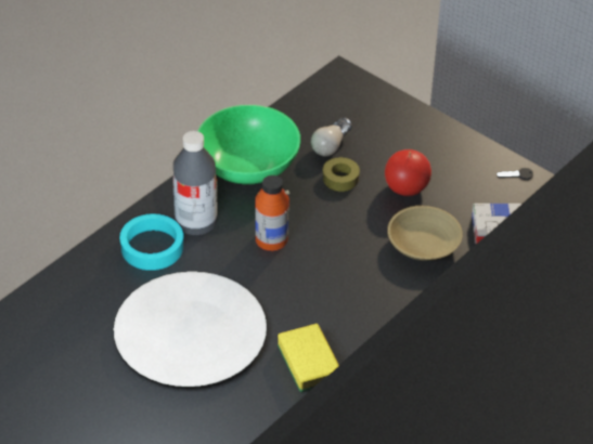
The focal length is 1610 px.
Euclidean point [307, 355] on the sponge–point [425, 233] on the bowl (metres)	0.3
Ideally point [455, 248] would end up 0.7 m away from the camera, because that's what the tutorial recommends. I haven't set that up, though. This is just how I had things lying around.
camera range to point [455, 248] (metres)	2.4
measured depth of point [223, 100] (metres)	4.1
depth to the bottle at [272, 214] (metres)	2.4
